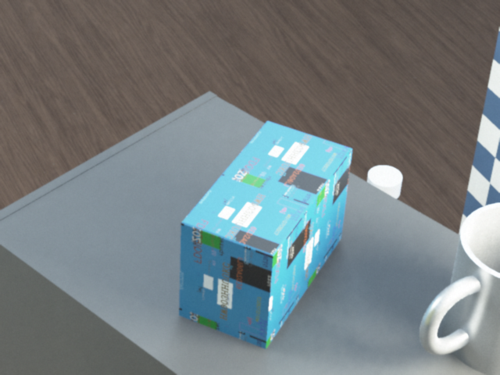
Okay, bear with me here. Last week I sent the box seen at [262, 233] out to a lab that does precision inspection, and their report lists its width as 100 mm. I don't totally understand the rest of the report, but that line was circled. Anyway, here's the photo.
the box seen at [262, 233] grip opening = 100 mm
